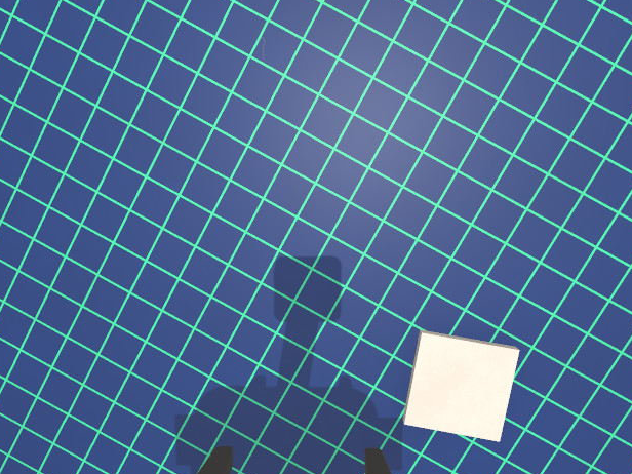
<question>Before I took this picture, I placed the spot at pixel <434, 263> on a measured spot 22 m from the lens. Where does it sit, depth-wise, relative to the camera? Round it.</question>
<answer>It looks closer to 22 cm, so I'd double-check that 22 m.</answer>
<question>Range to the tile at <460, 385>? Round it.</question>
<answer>22 cm</answer>
